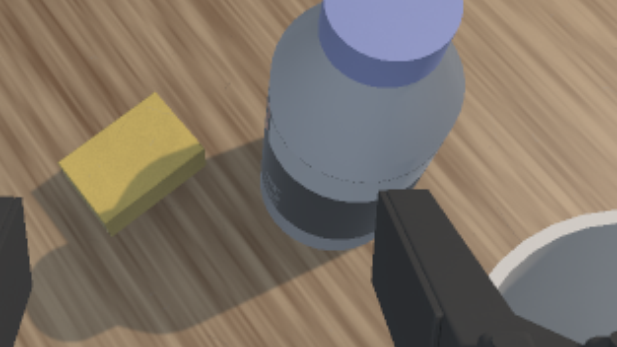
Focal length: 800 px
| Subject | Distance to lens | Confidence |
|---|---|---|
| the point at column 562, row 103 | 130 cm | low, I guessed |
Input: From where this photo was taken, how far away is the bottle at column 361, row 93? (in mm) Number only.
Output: 190
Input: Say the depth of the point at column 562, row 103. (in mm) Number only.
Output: 312
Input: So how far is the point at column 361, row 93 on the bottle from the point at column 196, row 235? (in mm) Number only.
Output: 113
